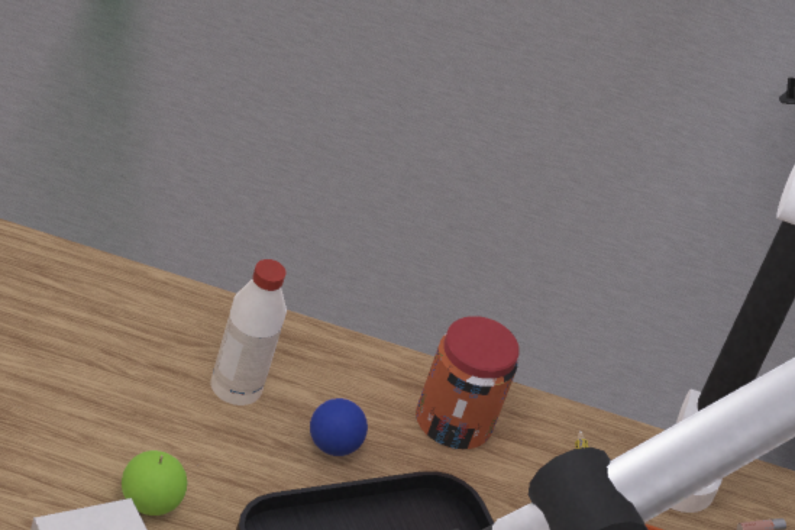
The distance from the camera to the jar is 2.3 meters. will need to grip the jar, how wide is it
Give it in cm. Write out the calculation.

Depth ≈ 230.0 cm, as given
Opposite edges: (430, 368), (504, 396)
Apparent size = √((504 - 430)² + (396 - 368)²) = 79 px
Focal length ≈ 2910 px
Actual size = depth × apparent size / focal length = 230.0 × 79 / 2910 = 6.2 cm
